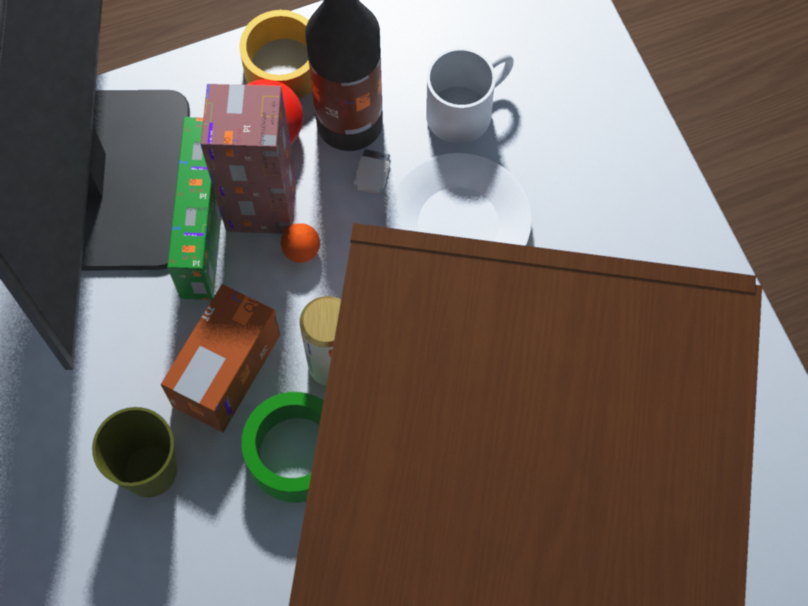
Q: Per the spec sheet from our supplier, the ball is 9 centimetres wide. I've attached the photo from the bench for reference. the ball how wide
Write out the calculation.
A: Physical size = 9.0 cm (your figure)
So the width is 9.0 cm.
